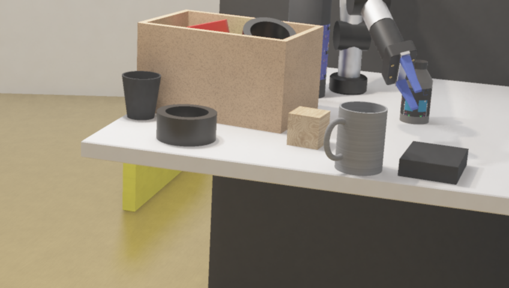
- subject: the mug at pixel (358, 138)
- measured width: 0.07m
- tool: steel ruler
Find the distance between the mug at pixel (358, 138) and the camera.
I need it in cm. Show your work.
True span ≈ 7.0 cm (given)
Endpoints: (324, 135), (384, 140)
Span in the image = √((384 − 324)² + (140 − 135)²) = 60 px
Focal length ≈ 990 px
Distance from the camera = focal length × true span ÷ span in the image = 990 × 7.0 ÷ 60 = 115.5 cm
